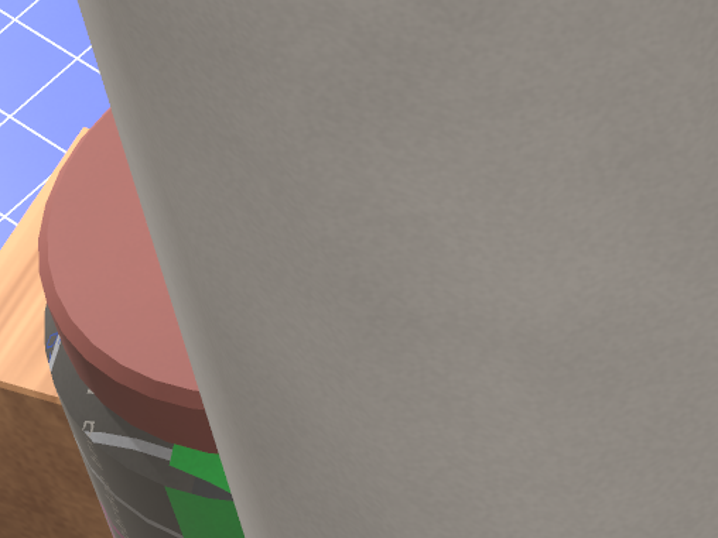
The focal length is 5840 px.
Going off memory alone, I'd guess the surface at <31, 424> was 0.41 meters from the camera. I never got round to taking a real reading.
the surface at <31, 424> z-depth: 1 meter.
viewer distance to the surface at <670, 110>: 0.49 meters.
